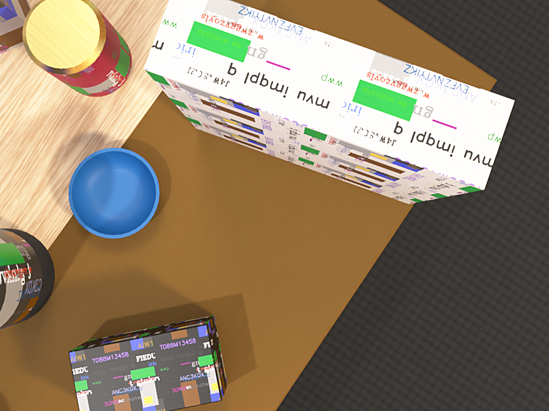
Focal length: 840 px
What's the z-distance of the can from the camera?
0.656 metres

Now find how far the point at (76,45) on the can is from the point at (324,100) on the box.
0.263 metres

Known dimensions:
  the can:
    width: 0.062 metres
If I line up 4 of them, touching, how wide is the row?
0.248 metres

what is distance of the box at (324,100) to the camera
0.481 metres

